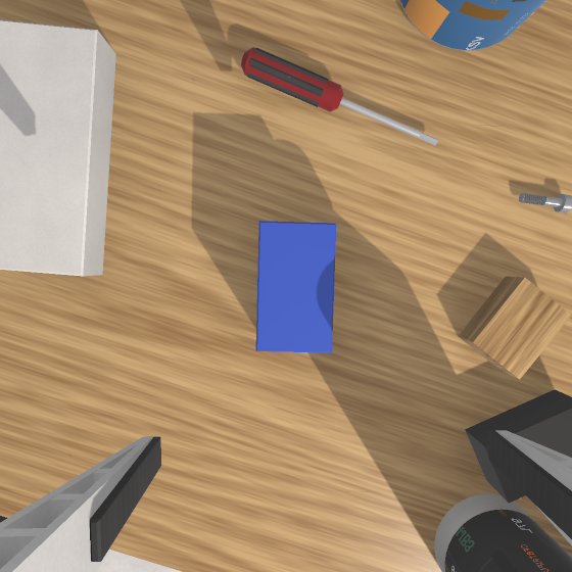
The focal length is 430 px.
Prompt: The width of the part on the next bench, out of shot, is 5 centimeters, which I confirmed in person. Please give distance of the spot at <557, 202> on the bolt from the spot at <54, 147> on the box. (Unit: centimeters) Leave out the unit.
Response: 25.3

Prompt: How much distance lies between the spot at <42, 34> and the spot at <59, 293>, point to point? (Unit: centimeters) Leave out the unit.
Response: 12.4

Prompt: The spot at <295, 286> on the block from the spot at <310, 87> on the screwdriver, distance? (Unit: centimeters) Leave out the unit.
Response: 10.2

